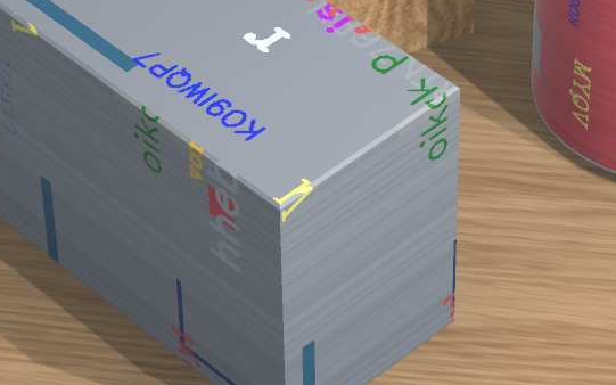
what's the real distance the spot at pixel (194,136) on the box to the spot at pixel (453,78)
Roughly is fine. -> 14 cm
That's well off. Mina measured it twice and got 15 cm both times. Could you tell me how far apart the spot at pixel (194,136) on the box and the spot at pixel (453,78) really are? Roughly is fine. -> 15 cm
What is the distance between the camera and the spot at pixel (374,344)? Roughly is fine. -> 77 cm
